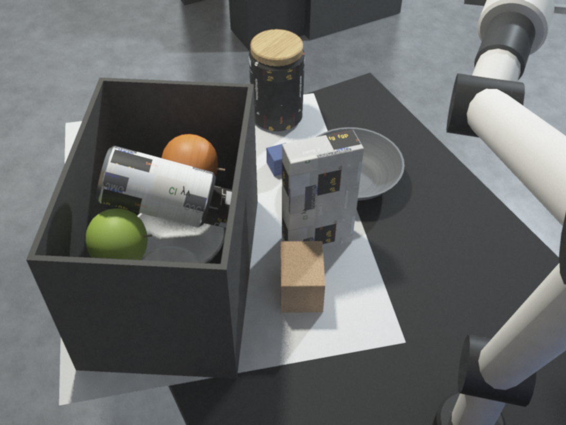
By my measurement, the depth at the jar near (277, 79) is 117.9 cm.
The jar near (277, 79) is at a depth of 117.9 cm.
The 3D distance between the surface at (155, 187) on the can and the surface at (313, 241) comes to 28 cm.
